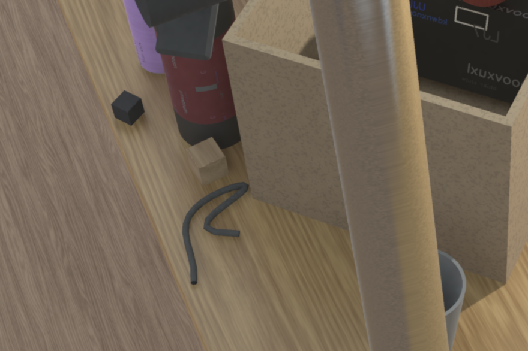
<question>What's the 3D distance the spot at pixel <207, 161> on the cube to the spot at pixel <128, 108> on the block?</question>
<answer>0.12 metres</answer>
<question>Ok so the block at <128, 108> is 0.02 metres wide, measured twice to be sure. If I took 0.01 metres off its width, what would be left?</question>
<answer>0.01 metres</answer>
